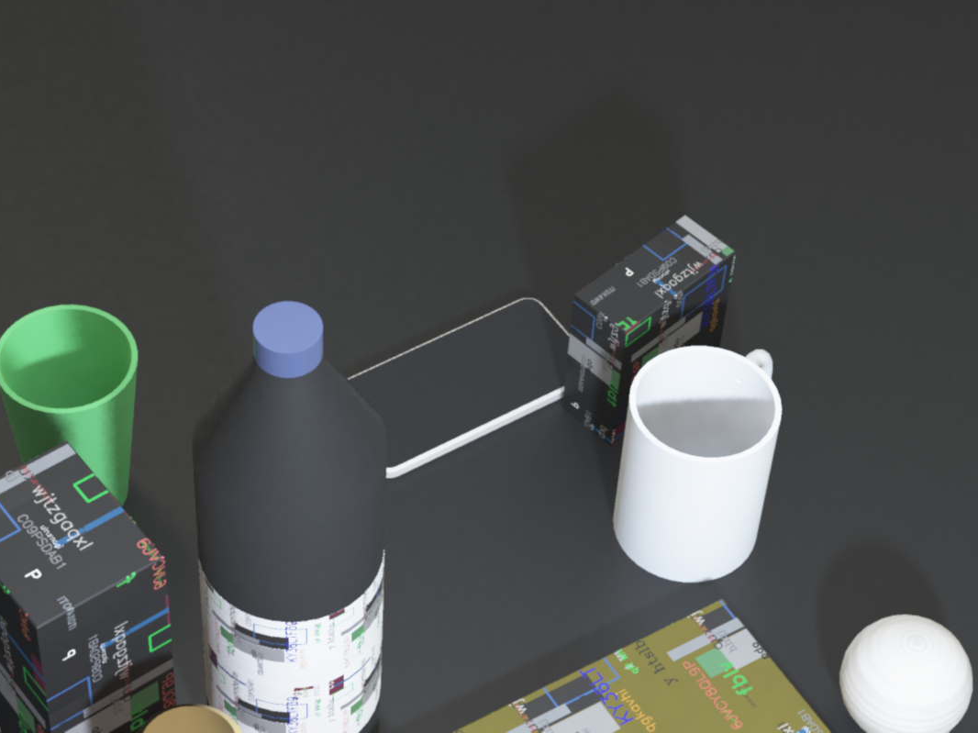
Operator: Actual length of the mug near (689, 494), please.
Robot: approximately 13 cm
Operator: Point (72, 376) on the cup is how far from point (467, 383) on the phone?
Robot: approximately 23 cm
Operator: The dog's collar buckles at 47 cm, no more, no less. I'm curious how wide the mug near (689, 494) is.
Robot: approximately 8 cm
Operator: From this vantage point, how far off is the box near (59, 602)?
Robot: approximately 121 cm
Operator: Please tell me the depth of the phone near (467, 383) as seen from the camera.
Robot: approximately 152 cm
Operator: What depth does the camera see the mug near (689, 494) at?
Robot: approximately 139 cm
